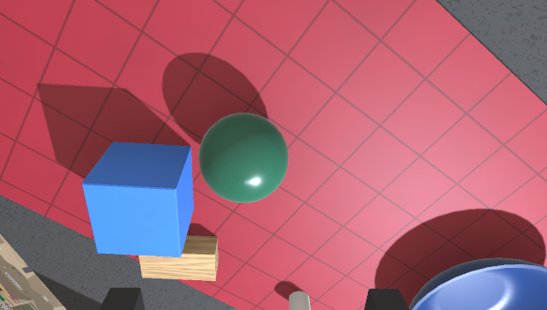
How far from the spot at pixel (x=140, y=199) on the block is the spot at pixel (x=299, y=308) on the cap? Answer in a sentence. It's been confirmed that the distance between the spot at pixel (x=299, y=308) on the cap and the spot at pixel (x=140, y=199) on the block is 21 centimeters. The spot at pixel (x=299, y=308) on the cap and the spot at pixel (x=140, y=199) on the block are 21 centimeters apart.
